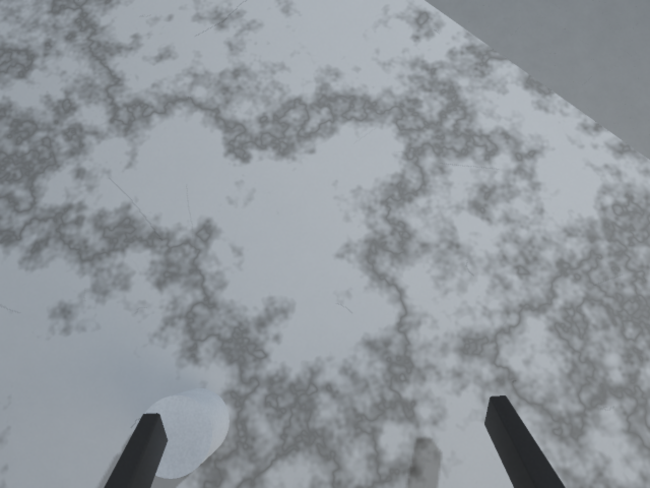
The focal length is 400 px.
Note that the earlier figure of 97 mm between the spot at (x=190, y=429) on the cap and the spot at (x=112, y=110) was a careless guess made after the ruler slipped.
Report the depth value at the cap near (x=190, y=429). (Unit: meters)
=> 0.119 m
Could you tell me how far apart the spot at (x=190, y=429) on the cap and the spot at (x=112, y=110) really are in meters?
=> 0.135 m
